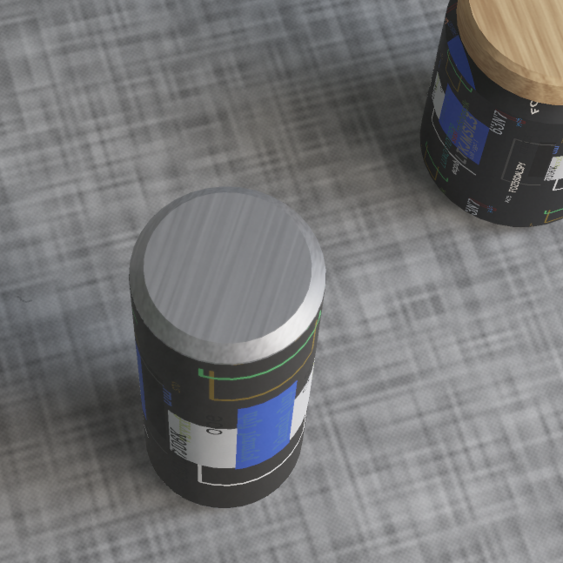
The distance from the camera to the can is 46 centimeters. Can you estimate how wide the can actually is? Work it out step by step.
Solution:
Distance = 46.0 cm, as given
Opposite edges: (136, 347), (316, 347)
Size in pixels = 316 - 136 = 180 px
Focal length ≈ 1670 px
Actual size = distance × size in pixels / focal length = 46.0 × 180 / 1670 = 5.0 cm
